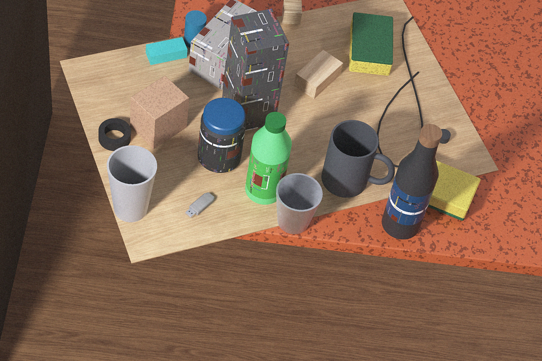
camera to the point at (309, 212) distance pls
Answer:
1.89 metres.
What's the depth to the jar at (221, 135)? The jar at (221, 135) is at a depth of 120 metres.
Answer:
It looks closer to 1.92 metres, so I'd double-check that 120 metres.
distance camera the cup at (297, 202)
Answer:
1.96 metres.
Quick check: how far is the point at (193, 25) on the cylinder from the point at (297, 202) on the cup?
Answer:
0.36 metres.
